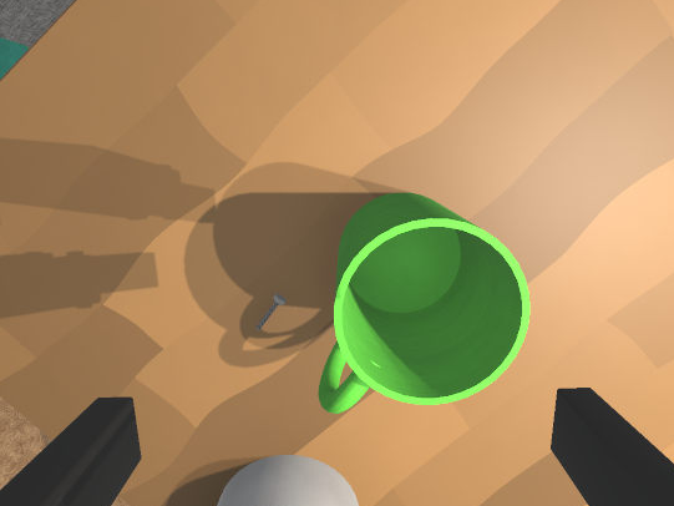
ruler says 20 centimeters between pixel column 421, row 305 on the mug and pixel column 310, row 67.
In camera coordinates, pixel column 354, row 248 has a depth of 25.4 centimeters.
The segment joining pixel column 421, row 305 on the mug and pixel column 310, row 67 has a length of 20 centimeters.
